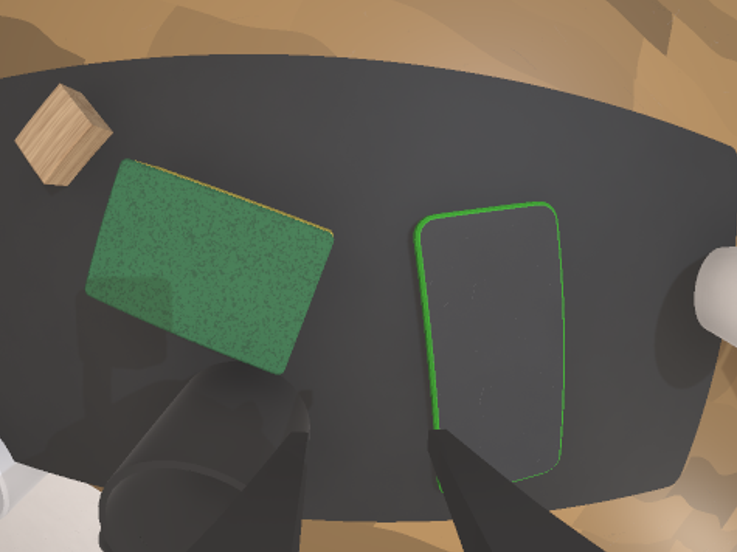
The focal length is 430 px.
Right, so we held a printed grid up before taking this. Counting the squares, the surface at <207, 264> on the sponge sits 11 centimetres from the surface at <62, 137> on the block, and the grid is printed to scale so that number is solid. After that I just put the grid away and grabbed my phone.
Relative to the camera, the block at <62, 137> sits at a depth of 17.2 centimetres.
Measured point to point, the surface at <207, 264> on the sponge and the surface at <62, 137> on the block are 11 centimetres apart.
